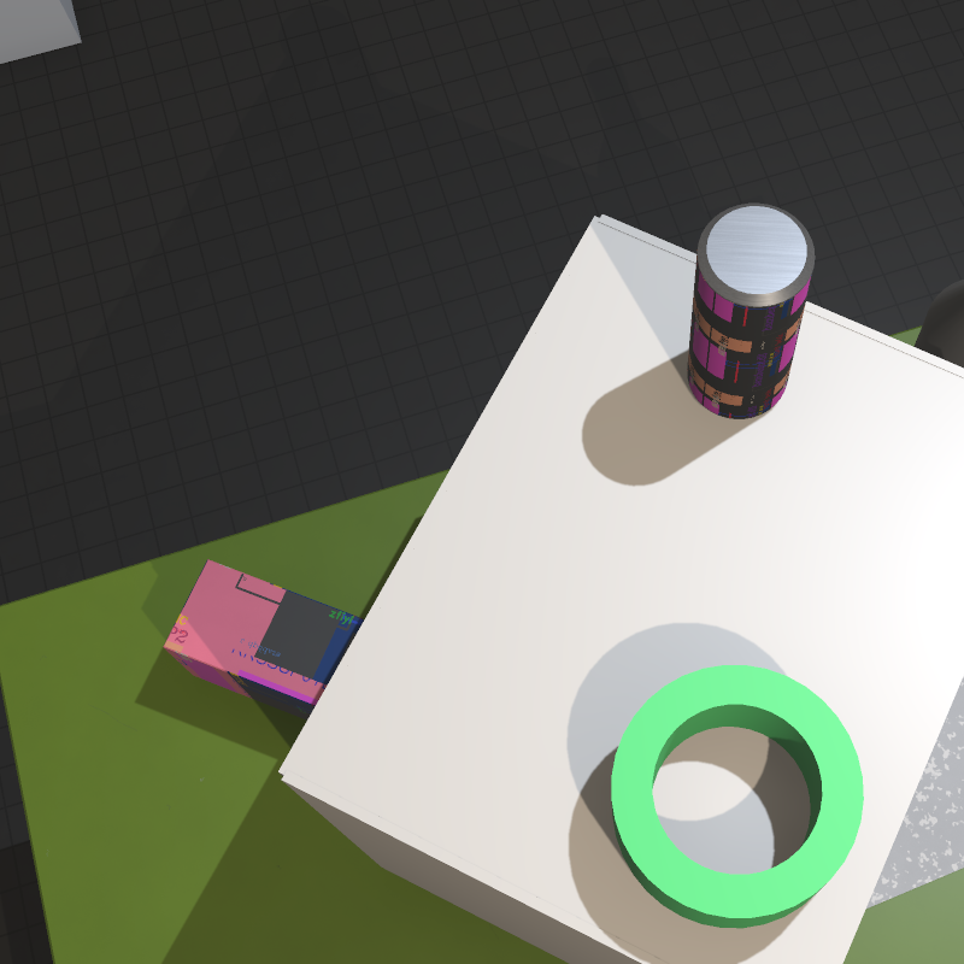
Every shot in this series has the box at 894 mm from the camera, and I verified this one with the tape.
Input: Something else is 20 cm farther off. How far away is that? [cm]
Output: That would be 109.4 cm.
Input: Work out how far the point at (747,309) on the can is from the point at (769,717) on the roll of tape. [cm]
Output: Straight line: 16.4 cm.
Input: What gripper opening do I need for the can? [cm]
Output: 4.4 cm
